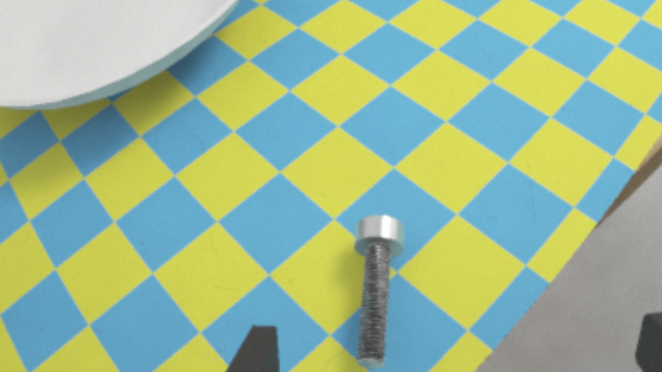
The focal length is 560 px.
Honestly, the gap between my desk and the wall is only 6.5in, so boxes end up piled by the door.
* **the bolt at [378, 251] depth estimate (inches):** 6.5
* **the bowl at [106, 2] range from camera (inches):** 10.9
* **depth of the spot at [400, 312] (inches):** 6.5
